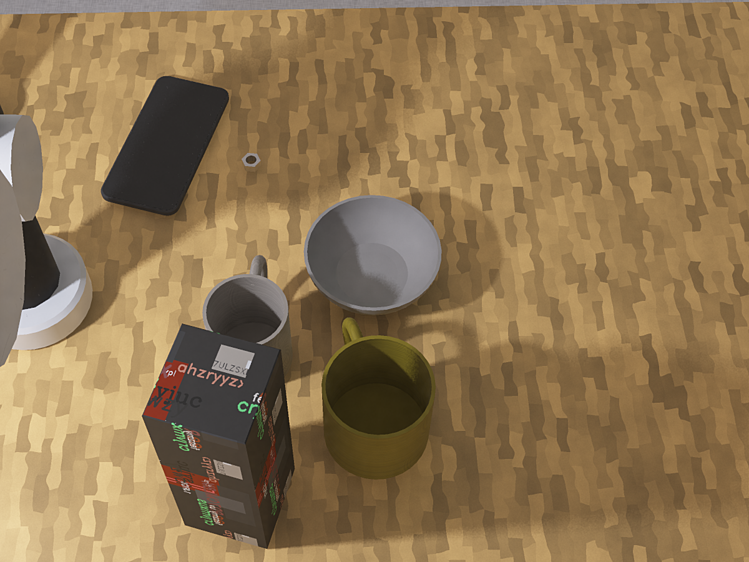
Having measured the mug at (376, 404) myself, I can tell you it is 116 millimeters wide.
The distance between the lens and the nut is 1343 millimeters.
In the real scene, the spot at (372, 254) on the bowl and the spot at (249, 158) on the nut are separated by 208 millimeters, point to point.
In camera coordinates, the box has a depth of 864 millimeters.
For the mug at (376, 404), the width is 116 millimeters.
